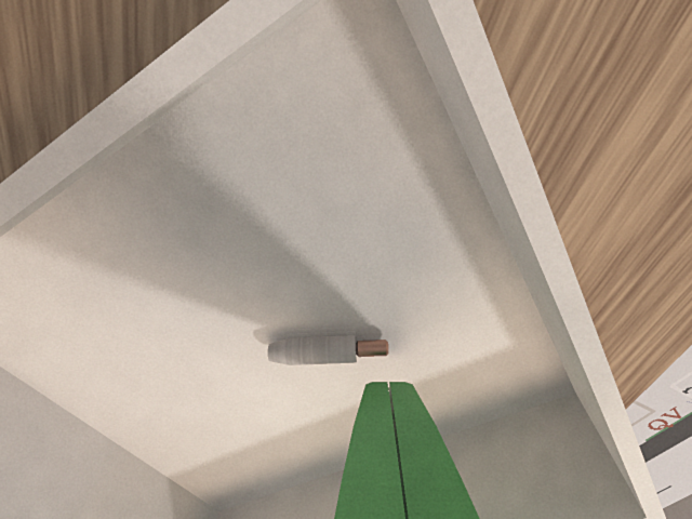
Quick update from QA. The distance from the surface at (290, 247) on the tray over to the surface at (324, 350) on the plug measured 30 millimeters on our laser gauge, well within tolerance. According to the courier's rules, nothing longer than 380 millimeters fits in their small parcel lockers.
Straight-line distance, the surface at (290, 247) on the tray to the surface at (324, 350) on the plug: 30 millimeters.
